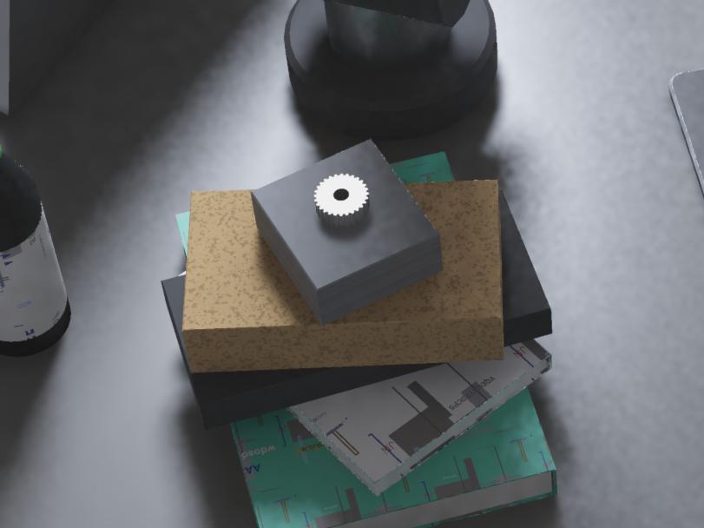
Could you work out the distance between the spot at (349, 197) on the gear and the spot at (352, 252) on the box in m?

0.03 m

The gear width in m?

0.03 m

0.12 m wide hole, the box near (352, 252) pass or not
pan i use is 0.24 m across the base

yes

